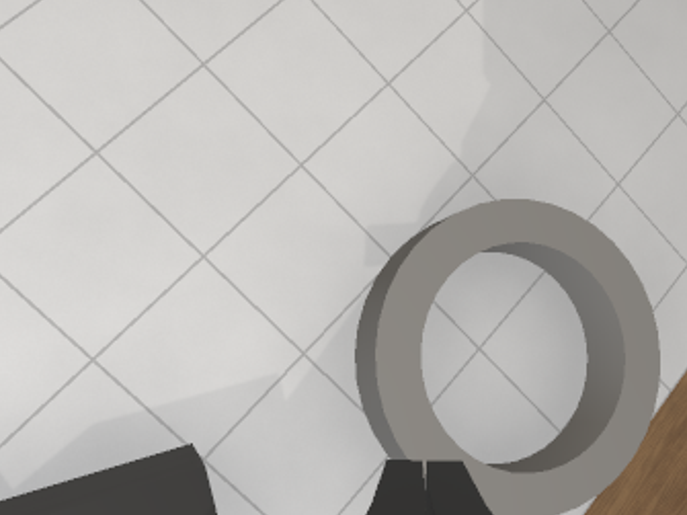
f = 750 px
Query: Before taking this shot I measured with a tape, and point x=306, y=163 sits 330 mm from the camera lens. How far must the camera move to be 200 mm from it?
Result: 130 mm
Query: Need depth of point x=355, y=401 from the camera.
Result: 321 mm
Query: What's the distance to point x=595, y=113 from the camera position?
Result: 371 mm
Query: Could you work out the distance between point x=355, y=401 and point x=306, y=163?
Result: 106 mm
